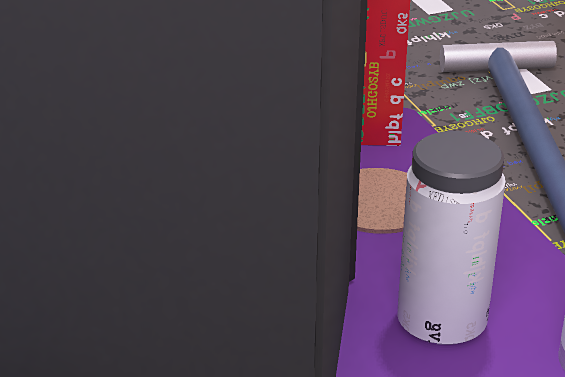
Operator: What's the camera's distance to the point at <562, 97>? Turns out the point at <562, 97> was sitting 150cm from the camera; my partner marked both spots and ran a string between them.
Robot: 150cm
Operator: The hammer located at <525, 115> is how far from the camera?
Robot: 140.2cm
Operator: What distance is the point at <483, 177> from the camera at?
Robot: 101.1cm
